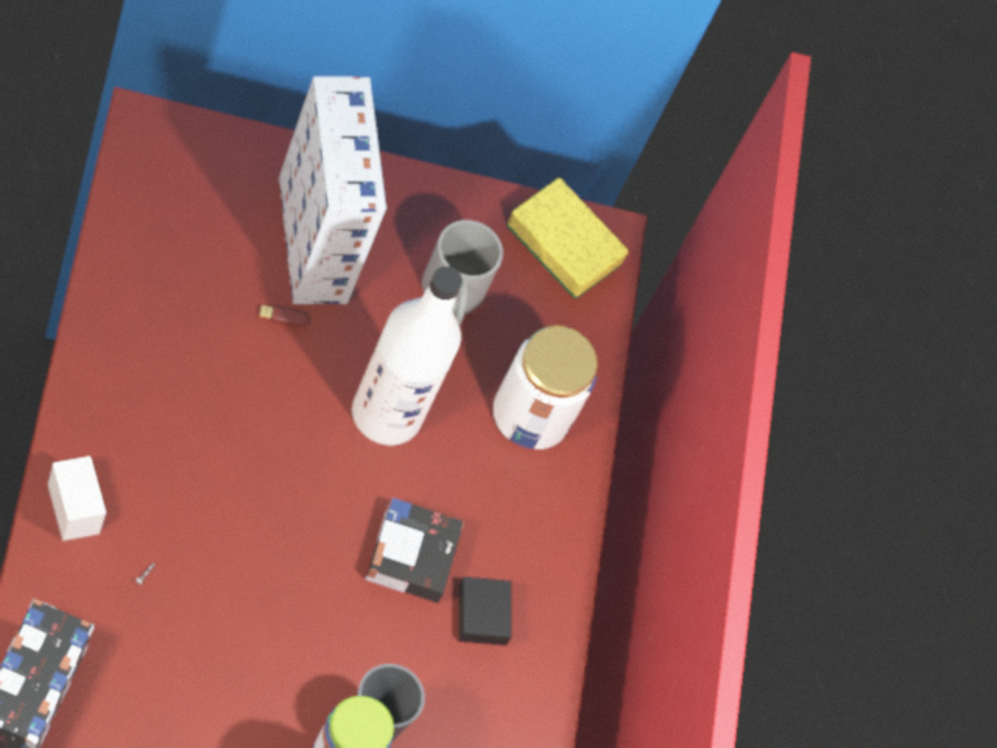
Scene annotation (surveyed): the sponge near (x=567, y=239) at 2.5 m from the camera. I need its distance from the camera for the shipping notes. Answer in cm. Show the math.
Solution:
Distance from the camera = 250.0 cm (your figure)
Answer: 250.0 cm
